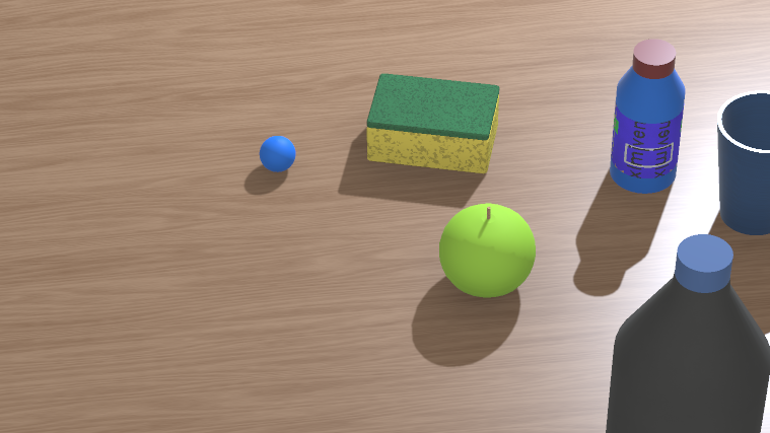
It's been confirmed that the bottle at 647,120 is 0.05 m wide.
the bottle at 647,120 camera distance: 1.85 m
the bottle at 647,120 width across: 0.05 m
